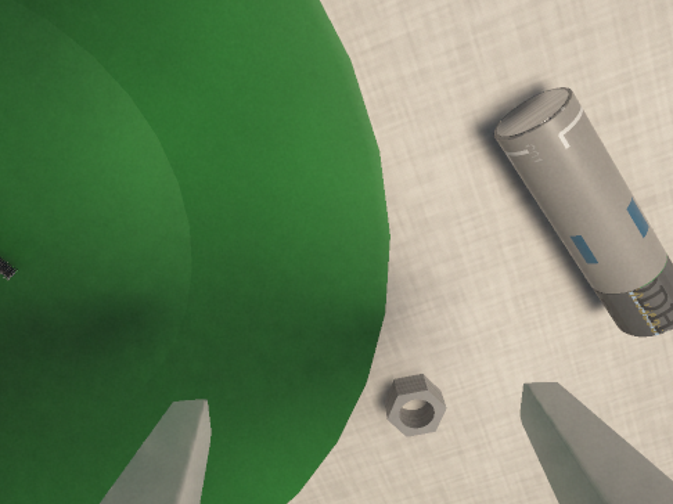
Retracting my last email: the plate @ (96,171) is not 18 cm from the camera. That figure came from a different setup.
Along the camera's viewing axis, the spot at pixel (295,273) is 16 cm out.
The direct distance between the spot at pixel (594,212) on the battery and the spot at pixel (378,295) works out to 6 cm.
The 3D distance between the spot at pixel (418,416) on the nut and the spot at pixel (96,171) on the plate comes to 12 cm.
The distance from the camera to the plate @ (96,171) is 15 cm.
